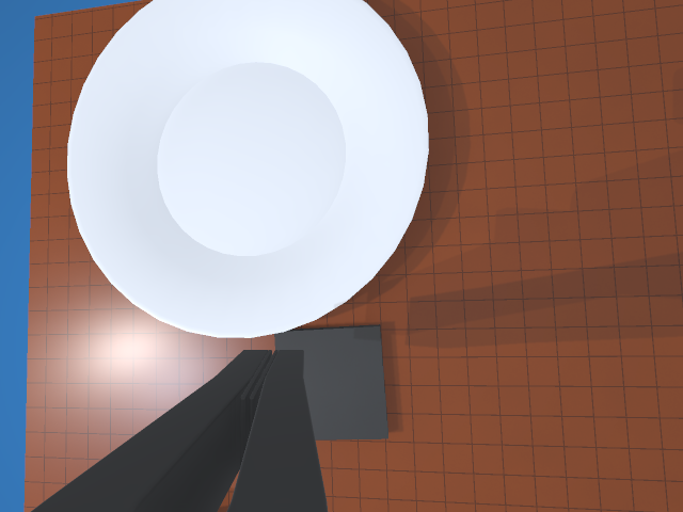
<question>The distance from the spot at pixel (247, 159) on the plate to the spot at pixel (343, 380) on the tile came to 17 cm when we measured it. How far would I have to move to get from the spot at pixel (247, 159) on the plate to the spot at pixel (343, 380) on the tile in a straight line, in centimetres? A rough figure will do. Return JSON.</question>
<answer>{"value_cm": 17}</answer>
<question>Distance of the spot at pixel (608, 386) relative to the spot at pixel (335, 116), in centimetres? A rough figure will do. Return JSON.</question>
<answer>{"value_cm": 25}</answer>
